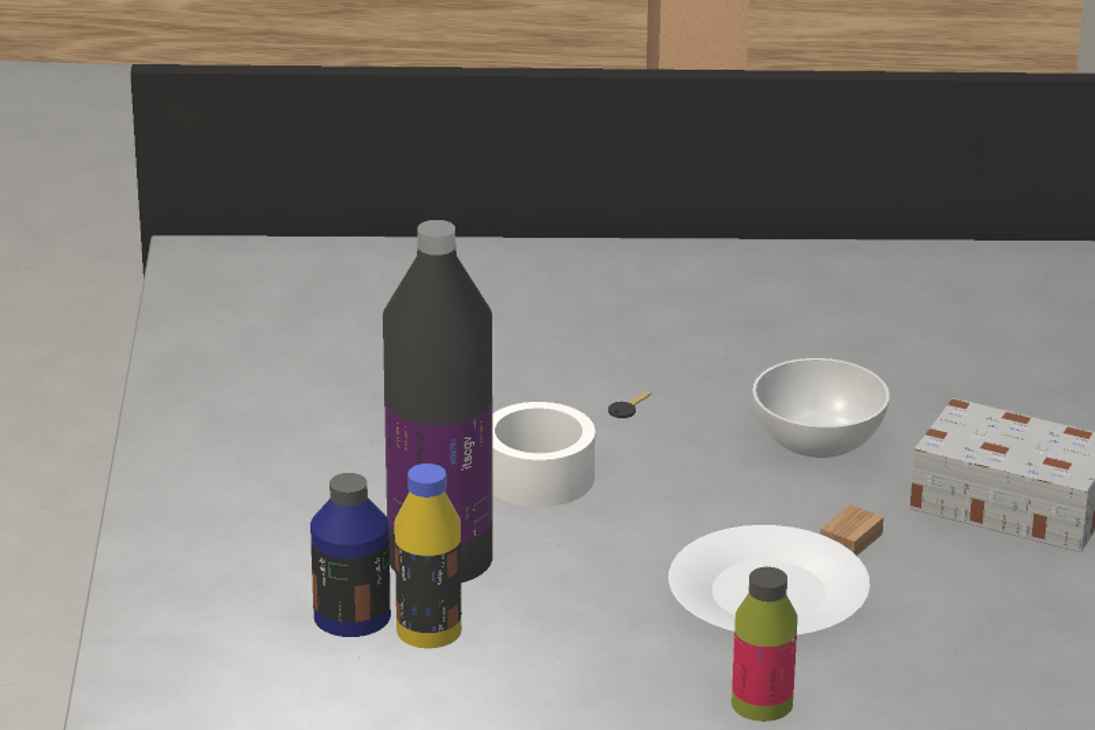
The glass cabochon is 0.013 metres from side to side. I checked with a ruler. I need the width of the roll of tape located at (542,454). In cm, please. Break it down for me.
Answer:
Depth ≈ 297.7 cm
Edge pixels: (492, 454), (593, 454)
Size in the image = 593 - 492 = 101 px
Focal length ≈ 3460 px
True size = depth × size in the image / focal length = 297.7 × 101 / 3460 = 8.7 cm
